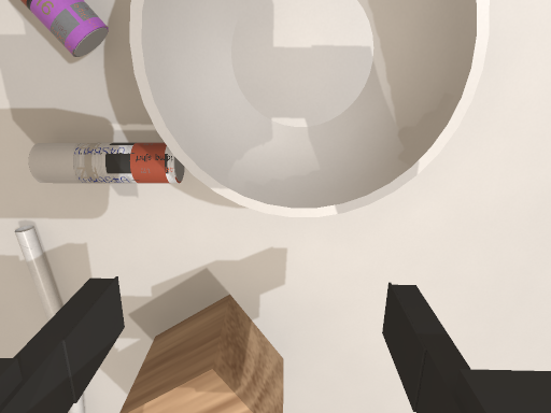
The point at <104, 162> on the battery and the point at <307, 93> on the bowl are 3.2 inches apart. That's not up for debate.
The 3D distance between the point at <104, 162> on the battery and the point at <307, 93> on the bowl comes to 3.2 inches.
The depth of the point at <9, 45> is 5.7 inches.
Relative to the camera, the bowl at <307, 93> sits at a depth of 5.6 inches.
